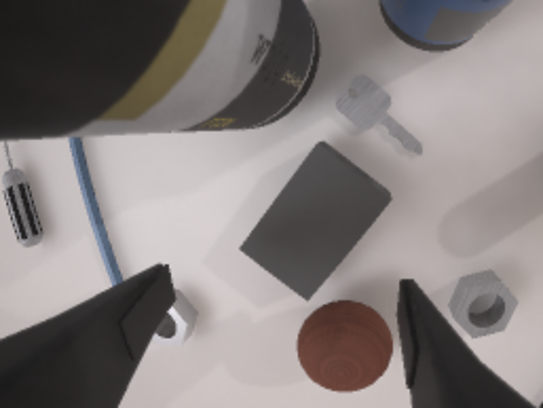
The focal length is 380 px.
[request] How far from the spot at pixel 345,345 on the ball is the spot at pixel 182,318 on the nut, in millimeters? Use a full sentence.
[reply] A straight line from the spot at pixel 182,318 on the nut to the spot at pixel 345,345 on the ball would be 82 mm long.
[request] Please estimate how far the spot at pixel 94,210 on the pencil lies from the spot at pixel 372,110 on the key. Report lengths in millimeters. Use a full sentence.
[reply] The Euclidean distance from the spot at pixel 94,210 on the pencil to the spot at pixel 372,110 on the key measures 148 mm.
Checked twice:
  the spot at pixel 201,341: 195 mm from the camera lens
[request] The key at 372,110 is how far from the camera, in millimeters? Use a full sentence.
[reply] Relative to the camera, the key at 372,110 sits at a depth of 147 mm.
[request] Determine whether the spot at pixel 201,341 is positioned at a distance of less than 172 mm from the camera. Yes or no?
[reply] no
